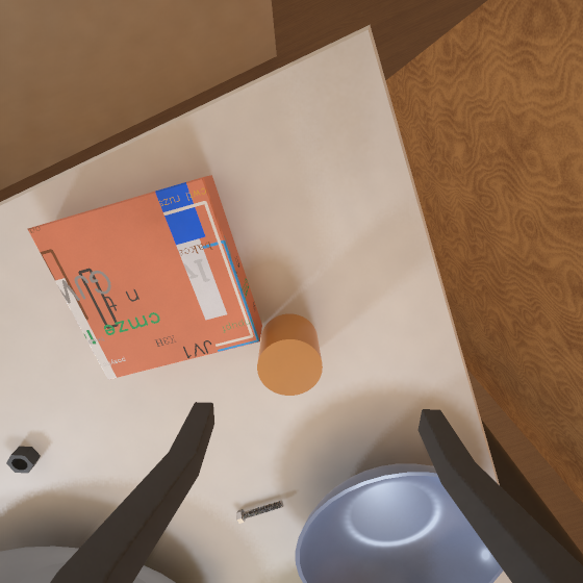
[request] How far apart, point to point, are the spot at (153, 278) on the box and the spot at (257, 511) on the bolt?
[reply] 0.2 metres
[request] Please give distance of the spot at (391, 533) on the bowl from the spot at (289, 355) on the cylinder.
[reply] 0.201 metres
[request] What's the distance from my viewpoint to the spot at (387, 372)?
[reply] 0.237 metres
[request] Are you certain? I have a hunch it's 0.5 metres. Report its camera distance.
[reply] 0.237 metres
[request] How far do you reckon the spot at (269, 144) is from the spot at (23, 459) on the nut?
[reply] 0.268 metres
